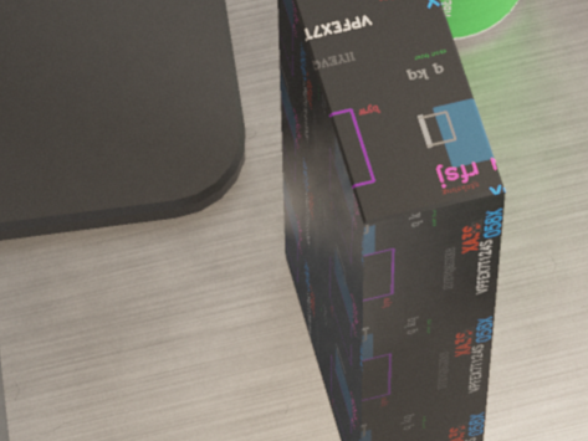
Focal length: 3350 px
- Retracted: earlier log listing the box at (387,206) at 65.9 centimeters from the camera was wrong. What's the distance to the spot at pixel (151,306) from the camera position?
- The camera depth at the spot at pixel (151,306) is 103.4 centimeters.
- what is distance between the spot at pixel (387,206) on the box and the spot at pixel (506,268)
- The vector from the spot at pixel (387,206) on the box to the spot at pixel (506,268) has a length of 19.5 centimeters.
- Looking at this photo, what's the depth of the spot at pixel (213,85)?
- Along the camera's viewing axis, the spot at pixel (213,85) is 106.1 centimeters out.
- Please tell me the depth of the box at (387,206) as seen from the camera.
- The camera depth at the box at (387,206) is 84.9 centimeters.
